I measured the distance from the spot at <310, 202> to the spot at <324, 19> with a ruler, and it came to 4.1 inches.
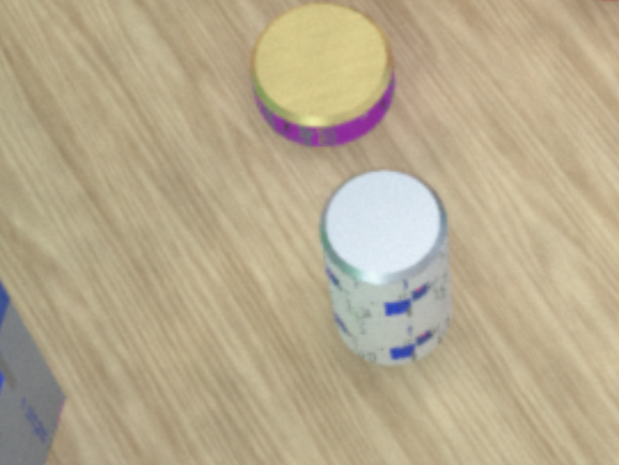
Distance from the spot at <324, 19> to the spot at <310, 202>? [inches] 4.1 inches
